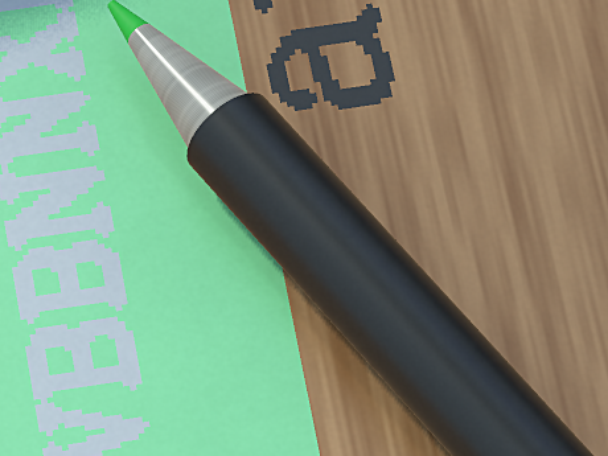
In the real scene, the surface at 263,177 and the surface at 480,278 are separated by 24 mm, point to point.
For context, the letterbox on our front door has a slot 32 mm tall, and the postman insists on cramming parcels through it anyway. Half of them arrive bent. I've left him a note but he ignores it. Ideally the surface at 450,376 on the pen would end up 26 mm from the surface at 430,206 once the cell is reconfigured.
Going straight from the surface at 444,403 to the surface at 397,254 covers 17 mm.
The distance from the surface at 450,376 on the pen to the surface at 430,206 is 28 mm.
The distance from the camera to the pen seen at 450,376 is 497 mm.
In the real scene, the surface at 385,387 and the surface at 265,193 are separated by 22 mm, point to point.
